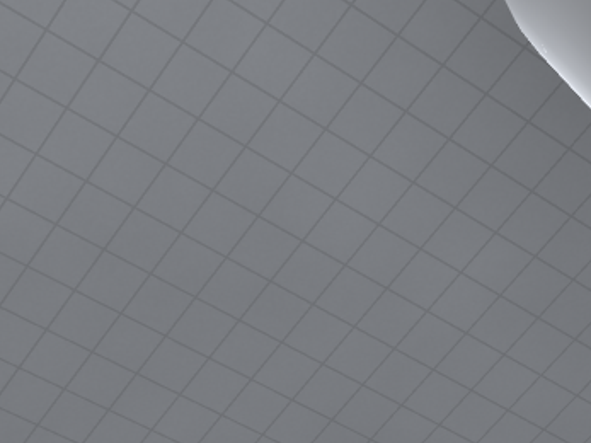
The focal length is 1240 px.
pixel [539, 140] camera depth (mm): 236
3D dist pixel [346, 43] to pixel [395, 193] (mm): 32
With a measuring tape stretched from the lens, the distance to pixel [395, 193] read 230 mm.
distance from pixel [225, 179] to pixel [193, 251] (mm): 16
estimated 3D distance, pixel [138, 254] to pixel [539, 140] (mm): 75
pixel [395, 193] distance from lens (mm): 230
